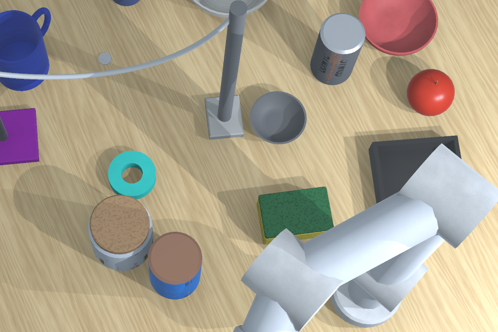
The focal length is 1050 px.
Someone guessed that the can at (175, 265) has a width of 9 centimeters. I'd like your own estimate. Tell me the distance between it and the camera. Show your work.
Real span ≈ 7.1 cm
Opposite edges: (148, 265), (201, 265)
Apparent span = 201 - 148 = 53 px
Distance = focal length · real span / apparent span = 1050 · 7.1 / 53 = 140.7 cm
